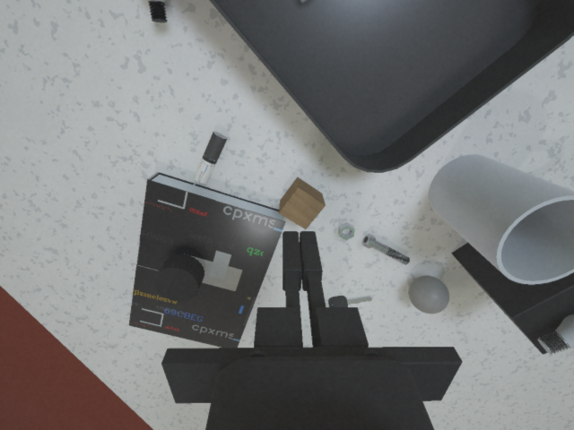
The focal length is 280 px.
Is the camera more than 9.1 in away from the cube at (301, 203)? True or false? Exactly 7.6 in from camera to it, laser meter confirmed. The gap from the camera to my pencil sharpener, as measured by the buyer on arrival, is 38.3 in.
False.
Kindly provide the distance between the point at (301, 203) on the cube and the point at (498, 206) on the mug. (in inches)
4.4 in.
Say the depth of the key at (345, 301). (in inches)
10.2 in.
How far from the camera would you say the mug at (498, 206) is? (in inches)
5.8 in.
